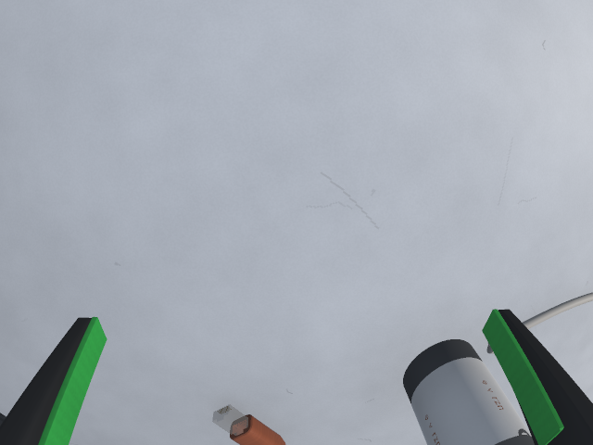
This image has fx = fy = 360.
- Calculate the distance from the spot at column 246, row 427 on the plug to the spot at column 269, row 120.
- 5.8 inches
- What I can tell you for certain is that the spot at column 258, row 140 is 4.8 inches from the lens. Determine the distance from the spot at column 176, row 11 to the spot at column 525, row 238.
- 6.9 inches
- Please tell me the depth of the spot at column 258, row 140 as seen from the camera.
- 4.8 inches
